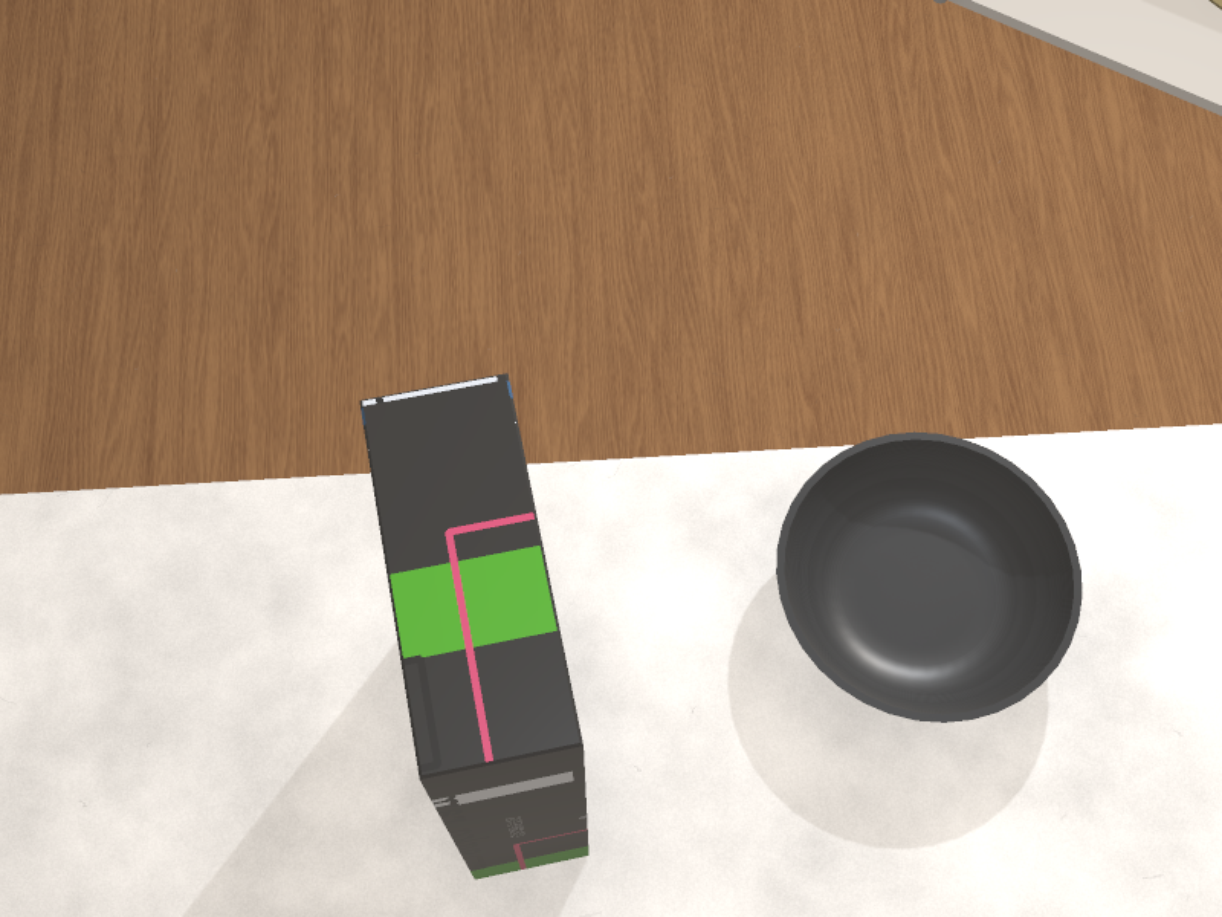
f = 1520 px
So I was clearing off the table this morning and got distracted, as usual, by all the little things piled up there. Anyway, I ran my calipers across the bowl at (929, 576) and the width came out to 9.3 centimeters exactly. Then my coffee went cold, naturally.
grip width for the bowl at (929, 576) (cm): 9.3
